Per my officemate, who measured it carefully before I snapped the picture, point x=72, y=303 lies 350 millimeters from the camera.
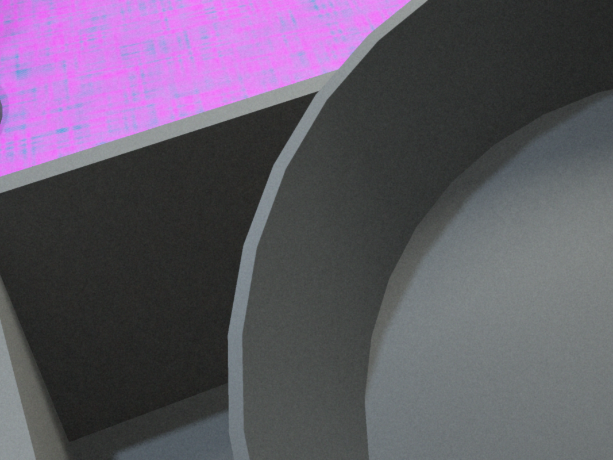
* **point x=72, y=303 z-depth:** 350 millimeters.
